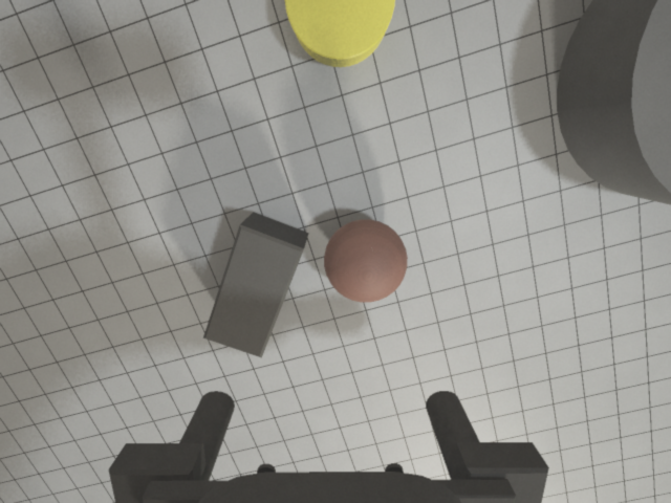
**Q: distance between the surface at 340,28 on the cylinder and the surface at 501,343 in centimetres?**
About 18.2 cm.

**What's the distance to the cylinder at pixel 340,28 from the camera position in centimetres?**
About 14.9 cm.

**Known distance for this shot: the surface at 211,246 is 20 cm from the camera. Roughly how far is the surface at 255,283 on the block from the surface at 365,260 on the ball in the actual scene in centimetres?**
About 5.2 cm.

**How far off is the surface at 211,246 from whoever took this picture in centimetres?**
20 cm.

